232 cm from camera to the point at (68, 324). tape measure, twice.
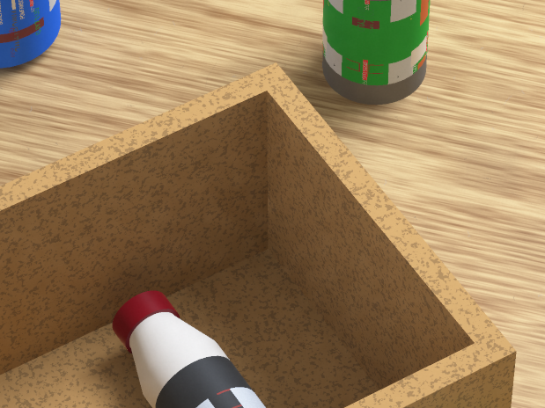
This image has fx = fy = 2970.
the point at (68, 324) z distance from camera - 232 cm.
